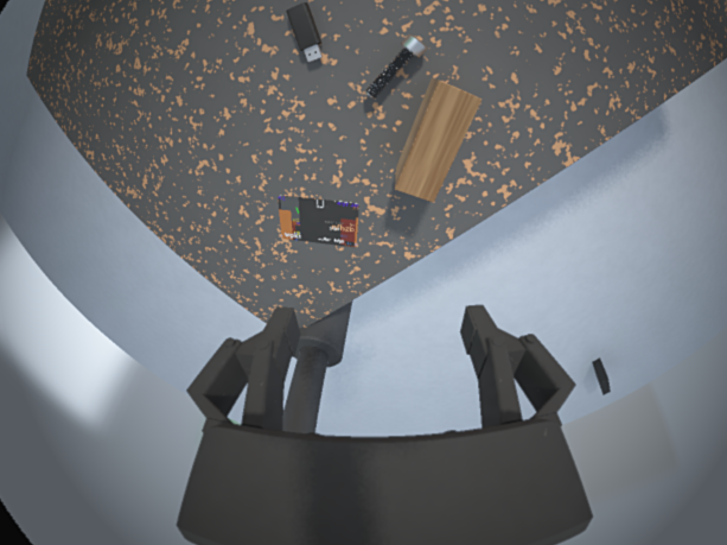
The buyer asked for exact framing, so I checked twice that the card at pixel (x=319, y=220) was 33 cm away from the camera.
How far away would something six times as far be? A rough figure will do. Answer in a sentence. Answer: That would be 198 cm.
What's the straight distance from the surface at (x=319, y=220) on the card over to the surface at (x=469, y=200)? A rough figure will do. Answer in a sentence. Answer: The 3D distance between the surface at (x=319, y=220) on the card and the surface at (x=469, y=200) comes to 17 cm.
